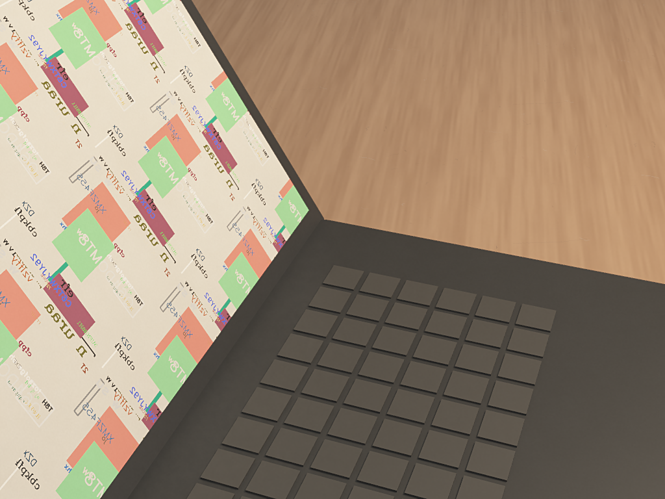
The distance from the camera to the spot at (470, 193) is 22.5 inches.
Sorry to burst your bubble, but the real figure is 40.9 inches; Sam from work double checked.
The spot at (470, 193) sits 40.9 inches from the camera.
